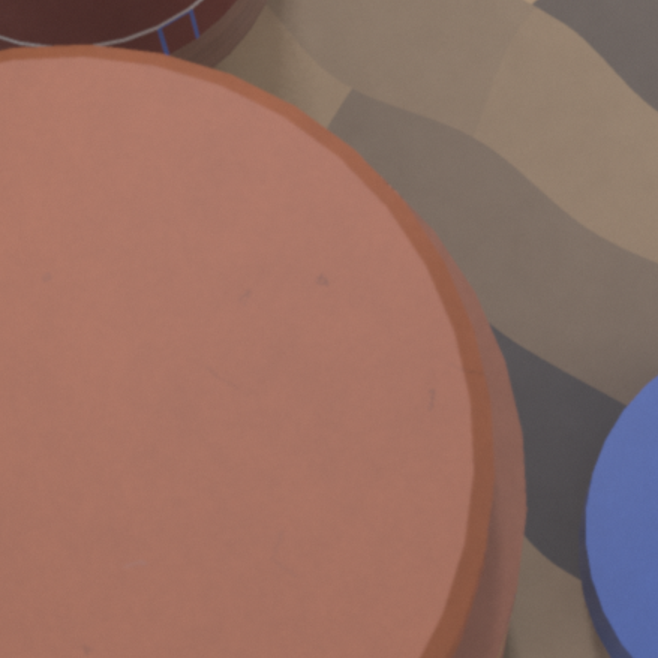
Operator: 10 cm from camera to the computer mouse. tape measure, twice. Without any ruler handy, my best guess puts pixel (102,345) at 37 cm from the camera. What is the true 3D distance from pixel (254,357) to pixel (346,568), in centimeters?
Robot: 2 cm
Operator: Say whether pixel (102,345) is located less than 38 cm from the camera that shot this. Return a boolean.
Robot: True
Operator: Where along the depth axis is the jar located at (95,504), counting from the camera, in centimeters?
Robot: 24 cm
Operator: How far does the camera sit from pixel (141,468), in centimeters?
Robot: 24 cm
